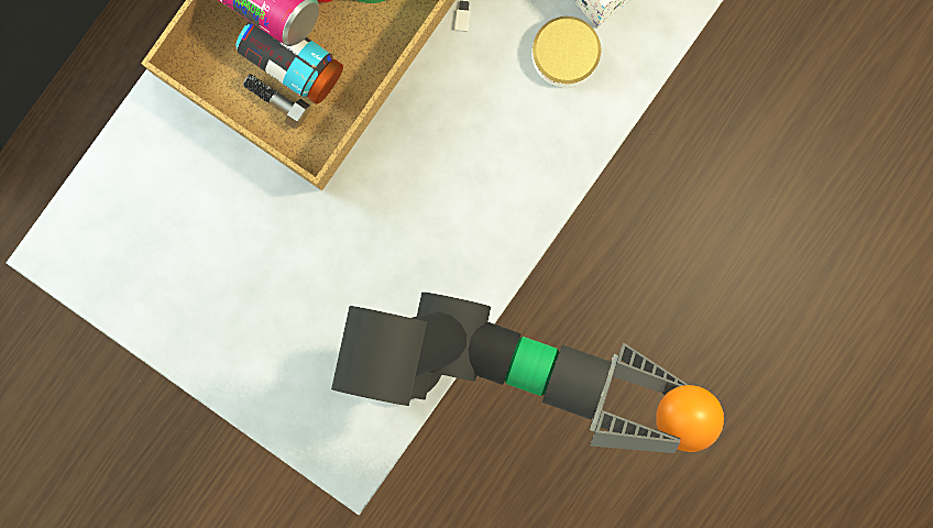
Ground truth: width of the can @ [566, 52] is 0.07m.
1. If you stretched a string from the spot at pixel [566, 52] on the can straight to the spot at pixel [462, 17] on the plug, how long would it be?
I get 0.12m.
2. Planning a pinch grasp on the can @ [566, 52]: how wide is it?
0.07m wide.
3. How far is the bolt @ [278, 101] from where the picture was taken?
Depth: 1.76m.
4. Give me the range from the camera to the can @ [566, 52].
1.76m from the camera.
